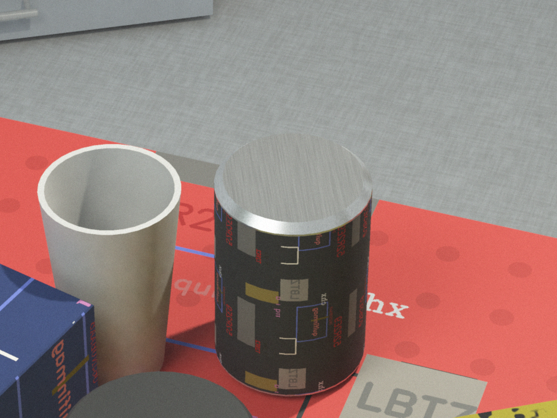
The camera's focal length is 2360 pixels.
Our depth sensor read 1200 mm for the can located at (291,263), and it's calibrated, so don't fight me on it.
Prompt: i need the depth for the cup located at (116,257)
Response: 1195 mm

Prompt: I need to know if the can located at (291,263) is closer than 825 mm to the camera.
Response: no

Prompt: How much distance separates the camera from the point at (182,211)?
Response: 1385 mm

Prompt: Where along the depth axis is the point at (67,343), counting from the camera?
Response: 1185 mm

